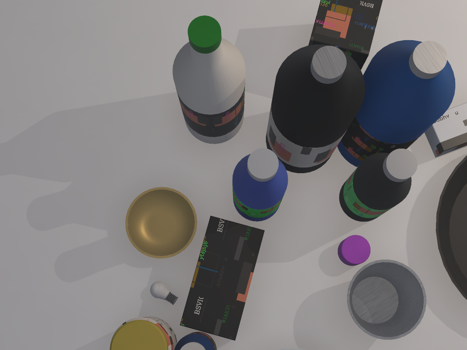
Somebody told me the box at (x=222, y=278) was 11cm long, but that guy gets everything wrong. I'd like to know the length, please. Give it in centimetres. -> About 12.8cm
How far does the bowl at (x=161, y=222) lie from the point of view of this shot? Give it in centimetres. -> About 96cm
